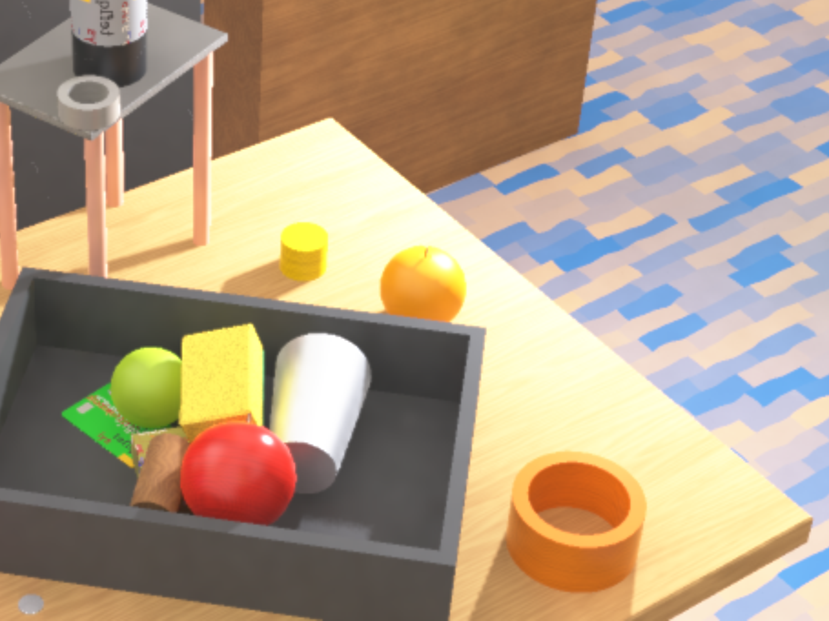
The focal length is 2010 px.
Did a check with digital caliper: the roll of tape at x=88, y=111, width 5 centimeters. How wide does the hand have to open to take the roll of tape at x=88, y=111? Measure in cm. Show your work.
Physical size ≈ 5.0 cm (as stated)
There's nothing to calculate: the width is 5.0 cm.
